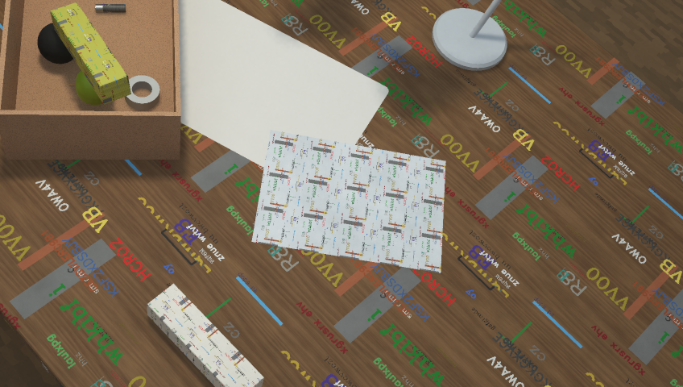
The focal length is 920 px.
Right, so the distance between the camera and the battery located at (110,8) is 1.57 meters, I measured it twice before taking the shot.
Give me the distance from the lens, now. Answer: 1.57 meters
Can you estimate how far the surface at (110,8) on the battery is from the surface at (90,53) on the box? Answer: 0.22 meters
